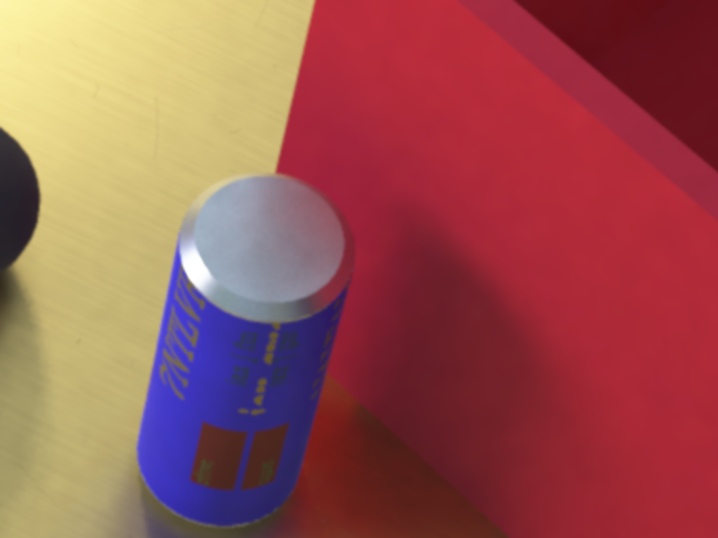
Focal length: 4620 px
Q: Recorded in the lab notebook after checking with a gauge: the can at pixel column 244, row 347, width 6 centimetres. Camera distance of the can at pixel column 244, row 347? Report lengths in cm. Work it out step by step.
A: Physical size = 6.0 cm (your figure)
Edge pixels: (160, 329), (325, 370)
Apparent size = sqrt((325 - 160)**2 + (370 - 329)**2) = 170 px
Depth = focal length * physical size / apparent size = 4620 * 6.0 / 170 = 163.1 cm
